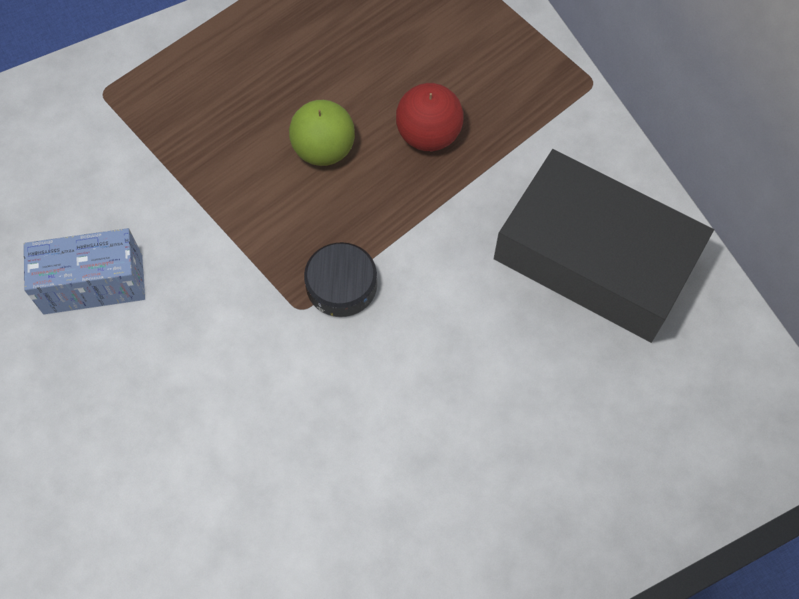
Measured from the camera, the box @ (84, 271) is 116 cm away.
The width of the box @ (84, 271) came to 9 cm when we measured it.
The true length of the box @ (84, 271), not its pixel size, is 14 cm.
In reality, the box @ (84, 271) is 9 cm wide.
